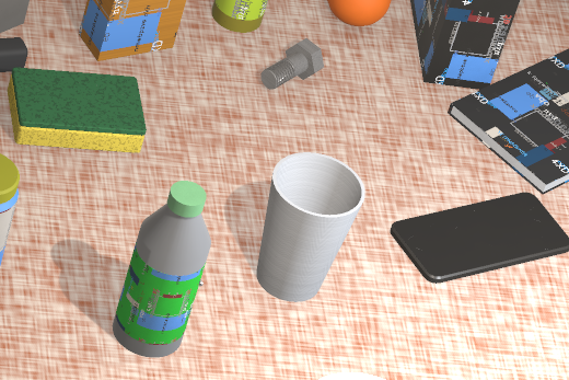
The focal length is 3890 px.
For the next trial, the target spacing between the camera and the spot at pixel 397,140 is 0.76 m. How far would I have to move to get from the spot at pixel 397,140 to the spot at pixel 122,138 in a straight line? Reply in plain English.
0.27 m
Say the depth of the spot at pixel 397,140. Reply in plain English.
About 3.52 m from the camera.
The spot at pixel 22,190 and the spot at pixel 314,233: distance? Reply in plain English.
Roughly 0.27 m.
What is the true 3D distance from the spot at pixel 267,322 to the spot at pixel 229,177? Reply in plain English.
0.18 m or so.
